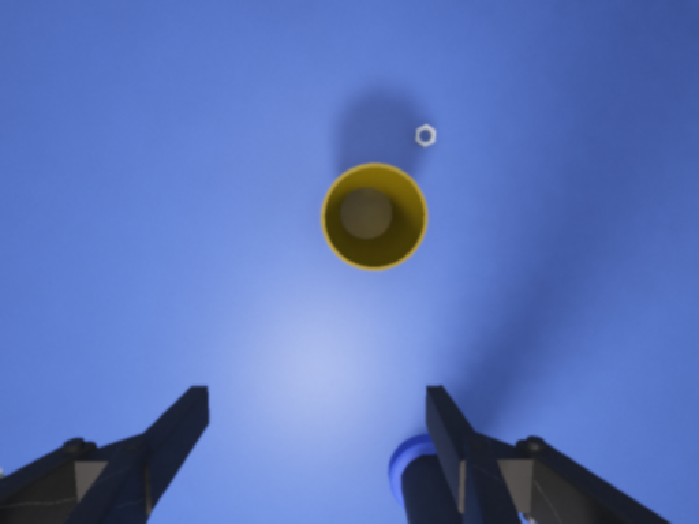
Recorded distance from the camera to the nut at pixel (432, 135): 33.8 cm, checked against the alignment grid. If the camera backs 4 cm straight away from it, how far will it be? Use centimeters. 37.8 cm
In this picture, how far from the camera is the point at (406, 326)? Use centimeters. 37.1 cm
